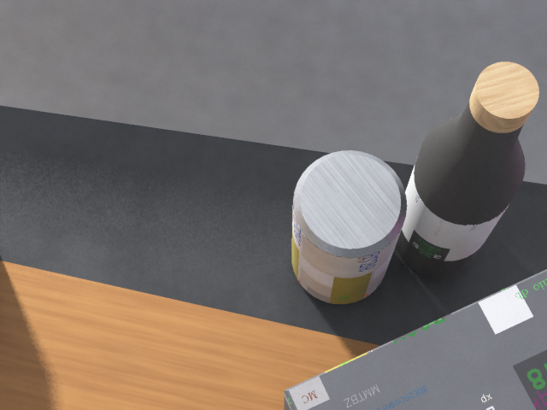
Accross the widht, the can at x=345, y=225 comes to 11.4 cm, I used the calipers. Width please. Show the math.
True size = 11.4 cm (given)
Answer: 11.4 cm
